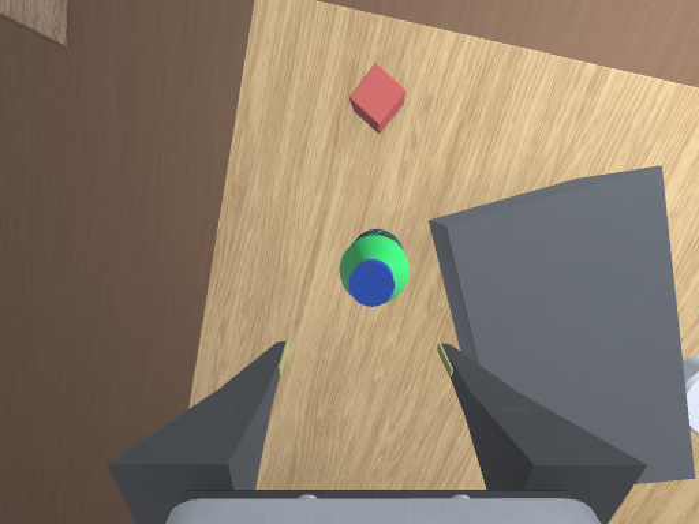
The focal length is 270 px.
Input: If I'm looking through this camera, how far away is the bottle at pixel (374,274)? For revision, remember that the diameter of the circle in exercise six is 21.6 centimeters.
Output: approx. 17.6 centimeters
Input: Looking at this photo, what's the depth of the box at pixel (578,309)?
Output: approx. 20.4 centimeters
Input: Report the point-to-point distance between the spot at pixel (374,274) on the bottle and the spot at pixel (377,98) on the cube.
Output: approx. 16.4 centimeters
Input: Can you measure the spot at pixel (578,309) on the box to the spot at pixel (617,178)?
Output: approx. 9.5 centimeters
